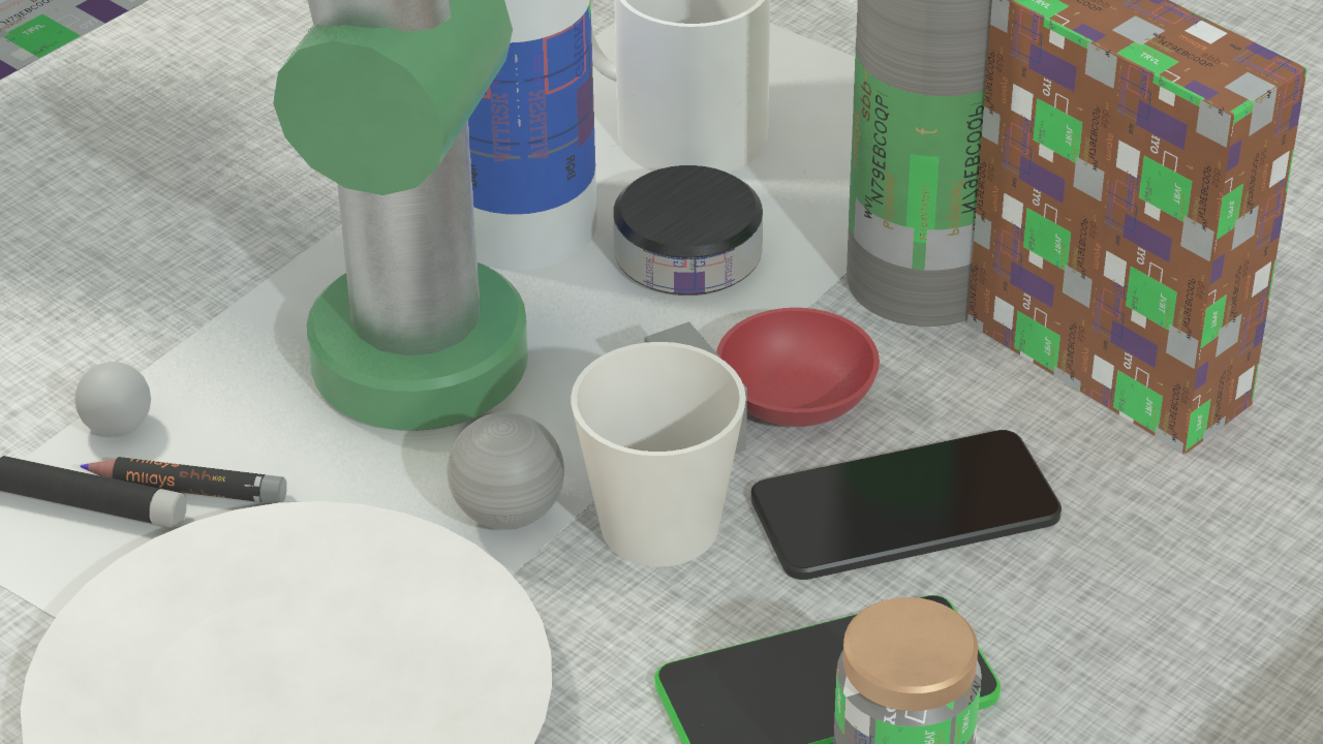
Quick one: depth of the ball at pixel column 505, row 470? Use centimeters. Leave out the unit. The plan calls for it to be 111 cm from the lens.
142
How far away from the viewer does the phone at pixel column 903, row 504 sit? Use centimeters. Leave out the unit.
146
